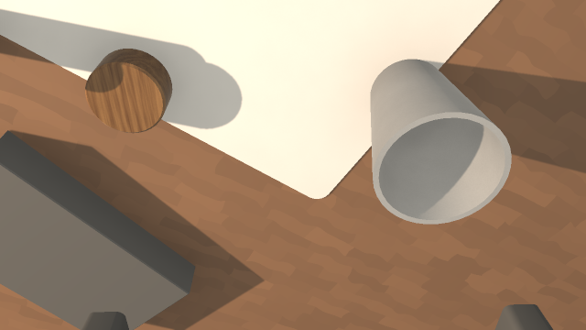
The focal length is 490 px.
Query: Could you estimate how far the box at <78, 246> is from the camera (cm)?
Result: 34.9 centimetres.
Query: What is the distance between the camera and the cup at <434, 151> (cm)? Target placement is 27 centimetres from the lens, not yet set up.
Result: 29.7 centimetres.
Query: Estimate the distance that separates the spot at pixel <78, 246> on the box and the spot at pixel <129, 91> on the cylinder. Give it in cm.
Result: 13.1 centimetres.
